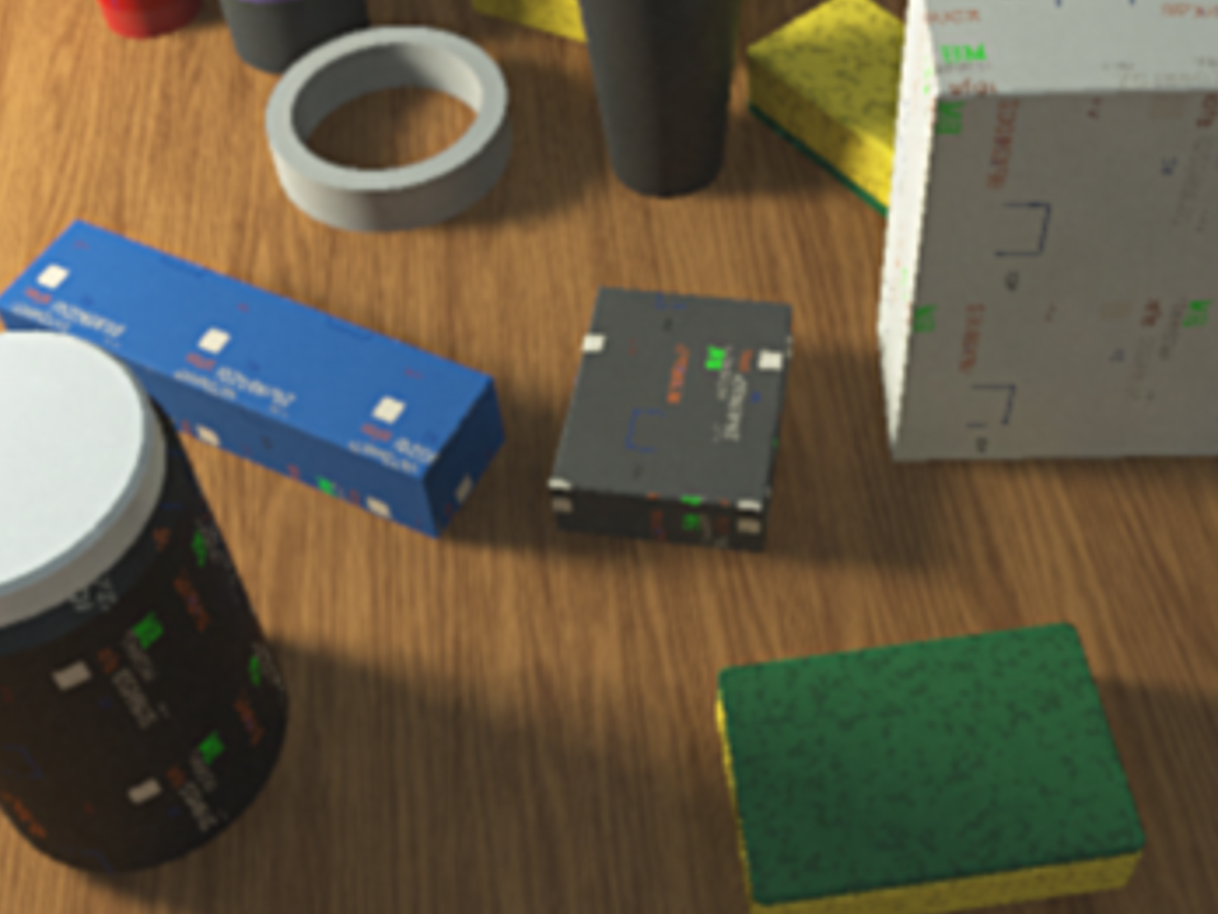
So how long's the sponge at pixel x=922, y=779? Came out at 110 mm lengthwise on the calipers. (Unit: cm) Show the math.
Physical size ≈ 11.0 cm (as stated)
There's nothing to calculate: the length is 11.0 cm.
